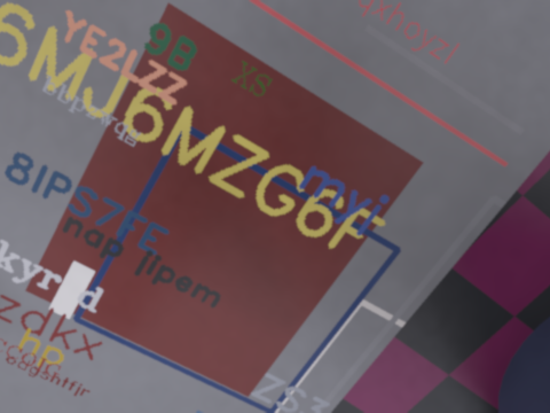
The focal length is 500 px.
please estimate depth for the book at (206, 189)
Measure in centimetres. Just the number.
11.6

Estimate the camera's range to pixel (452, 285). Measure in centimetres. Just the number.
14

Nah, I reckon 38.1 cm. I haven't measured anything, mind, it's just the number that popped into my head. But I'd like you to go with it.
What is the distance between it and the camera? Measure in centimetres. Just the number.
14

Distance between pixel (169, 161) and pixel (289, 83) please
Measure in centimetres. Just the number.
3.2

